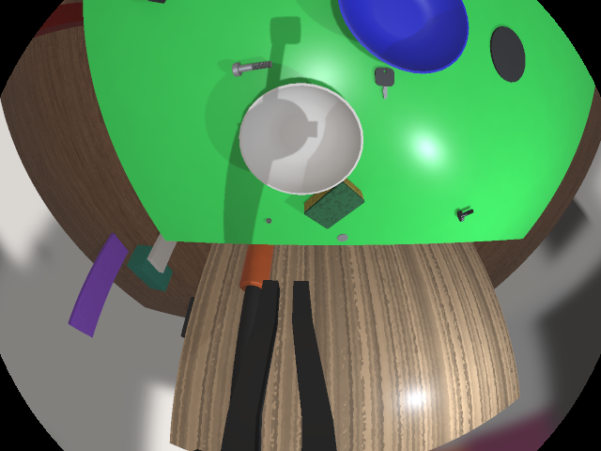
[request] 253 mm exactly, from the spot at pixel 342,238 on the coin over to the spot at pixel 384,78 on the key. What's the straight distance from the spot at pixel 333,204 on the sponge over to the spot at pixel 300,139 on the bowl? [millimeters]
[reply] 93 mm
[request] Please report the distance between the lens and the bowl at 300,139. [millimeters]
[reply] 218 mm
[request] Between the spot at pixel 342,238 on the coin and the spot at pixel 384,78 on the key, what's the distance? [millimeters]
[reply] 253 mm
